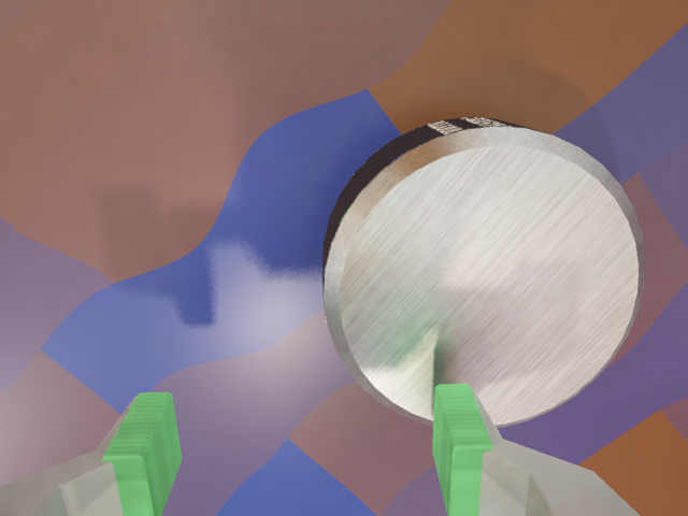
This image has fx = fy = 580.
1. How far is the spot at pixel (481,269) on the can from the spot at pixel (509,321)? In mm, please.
17 millimetres
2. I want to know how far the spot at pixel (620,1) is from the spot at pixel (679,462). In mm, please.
160 millimetres
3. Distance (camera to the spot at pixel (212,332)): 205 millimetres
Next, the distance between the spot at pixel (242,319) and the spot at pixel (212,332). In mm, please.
12 millimetres
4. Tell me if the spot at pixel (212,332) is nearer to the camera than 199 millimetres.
No
